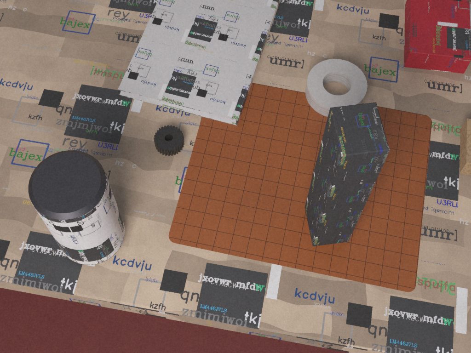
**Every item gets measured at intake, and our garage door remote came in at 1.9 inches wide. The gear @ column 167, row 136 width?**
1.2 inches

